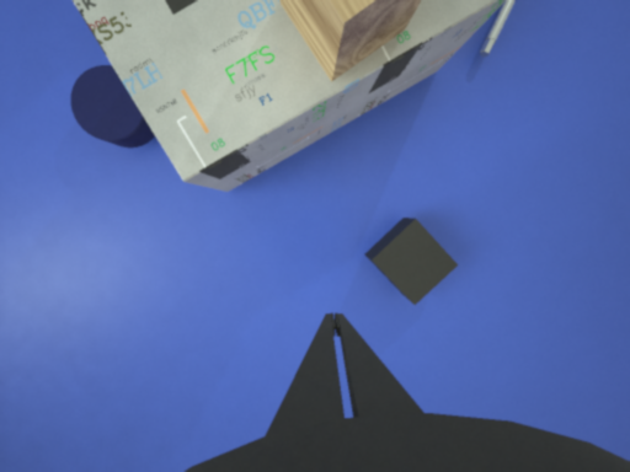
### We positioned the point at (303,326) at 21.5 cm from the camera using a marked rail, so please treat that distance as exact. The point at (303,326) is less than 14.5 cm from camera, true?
nope

